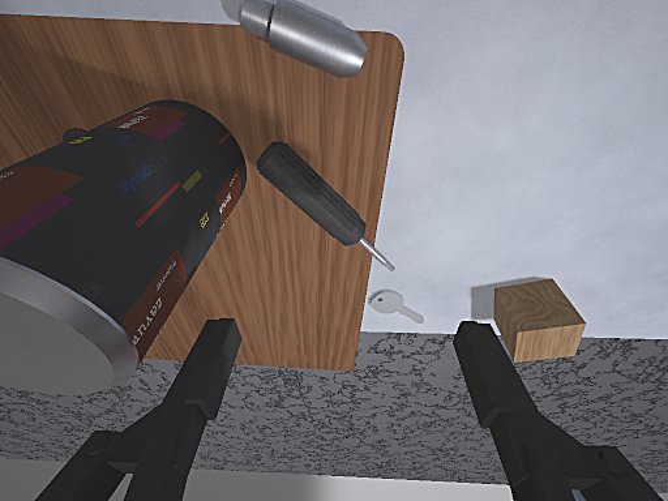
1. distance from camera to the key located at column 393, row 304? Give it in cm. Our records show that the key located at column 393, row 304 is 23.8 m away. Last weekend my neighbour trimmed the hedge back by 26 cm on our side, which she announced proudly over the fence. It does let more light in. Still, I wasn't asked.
I think there's been a mix-up: it looks like 23.8 cm, not 23.8 m.
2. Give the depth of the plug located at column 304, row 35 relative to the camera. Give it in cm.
11.3 cm
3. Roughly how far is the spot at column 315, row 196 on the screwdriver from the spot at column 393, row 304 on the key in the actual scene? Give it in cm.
12.6 cm
